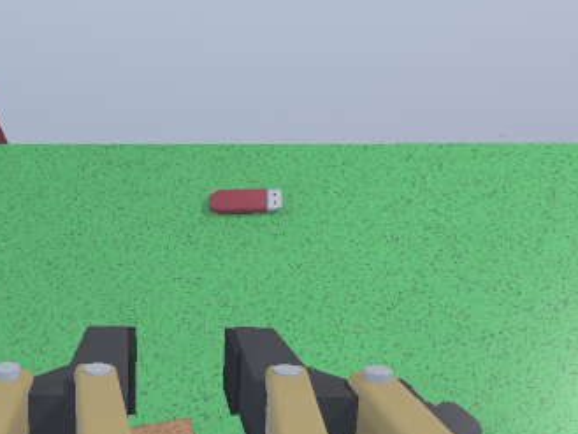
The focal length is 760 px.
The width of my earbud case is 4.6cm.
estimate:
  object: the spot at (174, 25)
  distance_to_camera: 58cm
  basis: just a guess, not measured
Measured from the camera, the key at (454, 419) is 42cm away.
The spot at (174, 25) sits 78cm from the camera.
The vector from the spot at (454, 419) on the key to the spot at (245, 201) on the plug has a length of 18cm.
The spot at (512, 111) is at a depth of 88cm.
